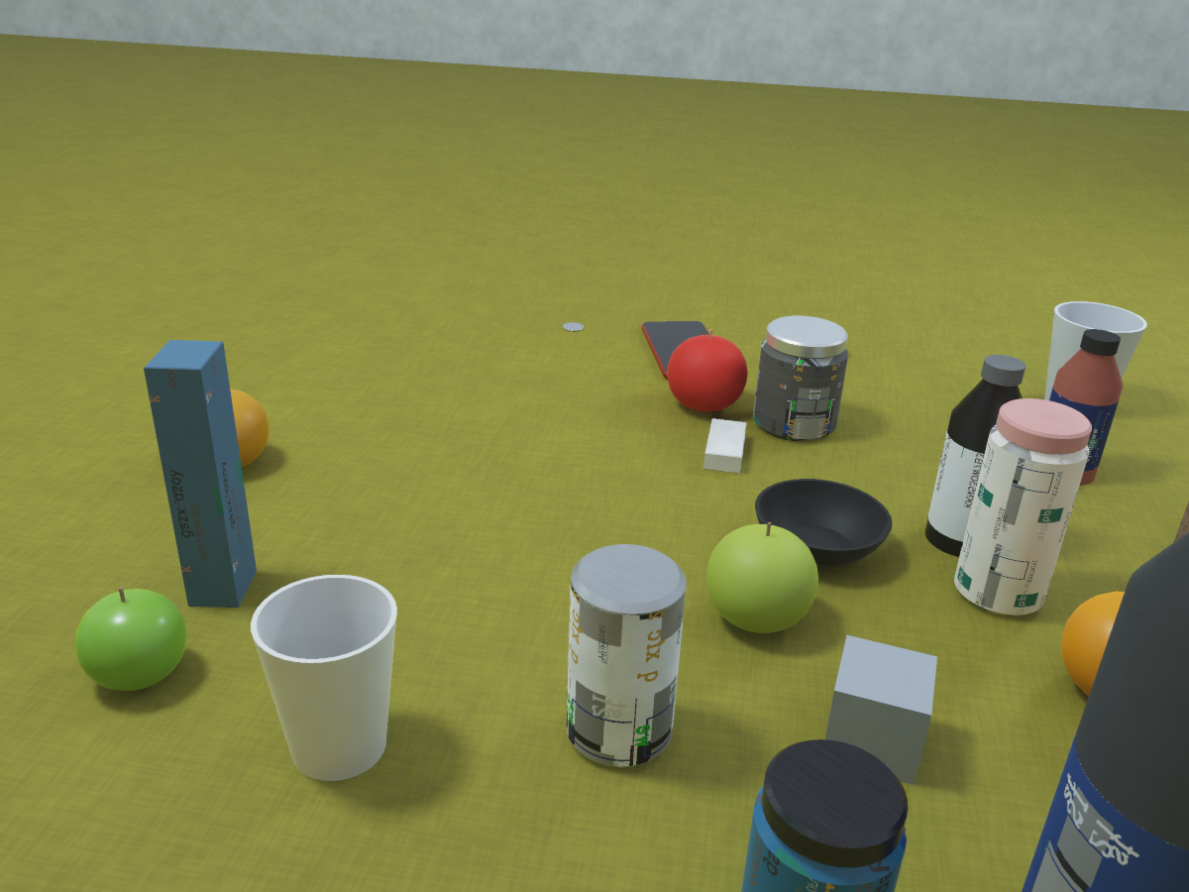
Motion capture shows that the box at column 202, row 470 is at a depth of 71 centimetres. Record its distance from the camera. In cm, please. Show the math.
Depth = 71.0 cm (as stated)
So the depth is 71.0 cm.
